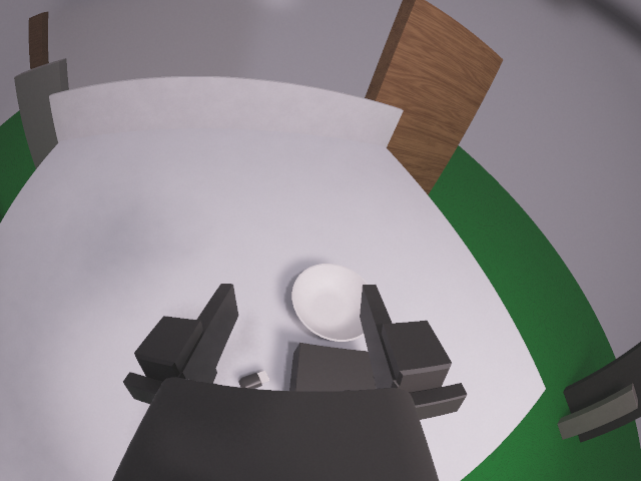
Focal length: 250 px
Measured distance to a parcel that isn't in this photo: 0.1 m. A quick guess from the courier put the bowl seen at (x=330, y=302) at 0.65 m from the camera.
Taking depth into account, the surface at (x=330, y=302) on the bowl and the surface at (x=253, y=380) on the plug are 0.2 m apart.
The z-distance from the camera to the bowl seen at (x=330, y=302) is 0.44 m.
